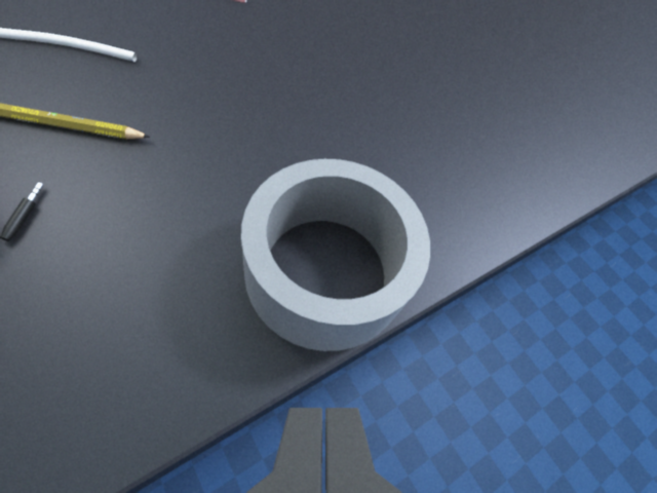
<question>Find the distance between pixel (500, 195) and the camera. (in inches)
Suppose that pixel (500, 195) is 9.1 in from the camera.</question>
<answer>9.1</answer>
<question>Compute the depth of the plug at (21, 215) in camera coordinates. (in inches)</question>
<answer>7</answer>
